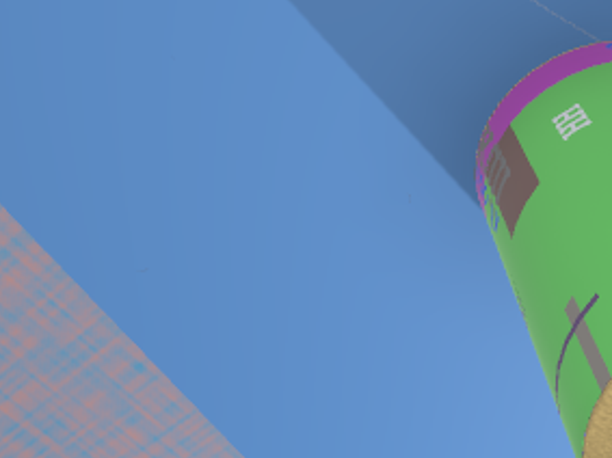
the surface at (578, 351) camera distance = 17.3 centimetres
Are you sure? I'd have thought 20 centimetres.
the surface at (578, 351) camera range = 17.3 centimetres
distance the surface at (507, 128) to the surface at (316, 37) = 5.4 centimetres
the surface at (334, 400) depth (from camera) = 31 centimetres
